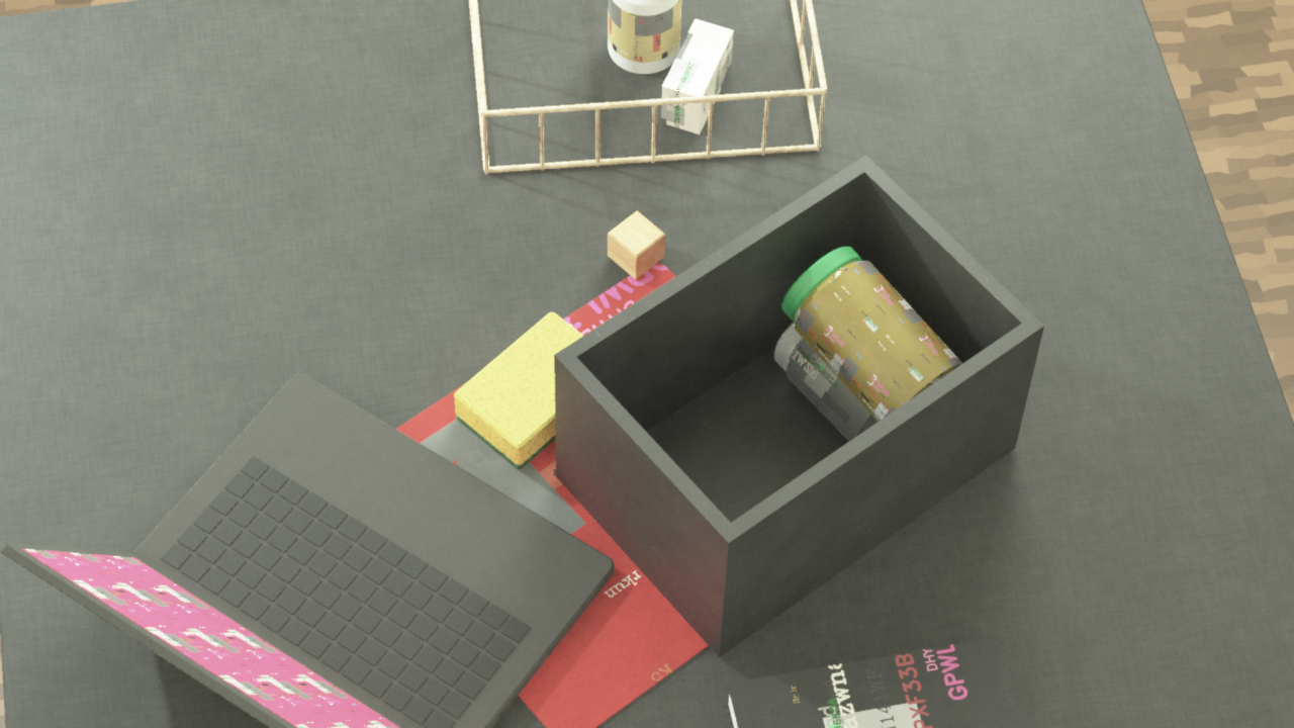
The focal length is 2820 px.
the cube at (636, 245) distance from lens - 2.3 metres
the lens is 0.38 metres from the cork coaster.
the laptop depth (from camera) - 2.1 metres
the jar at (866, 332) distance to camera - 2.1 metres
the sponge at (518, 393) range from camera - 2.2 metres
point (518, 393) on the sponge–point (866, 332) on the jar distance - 0.3 metres
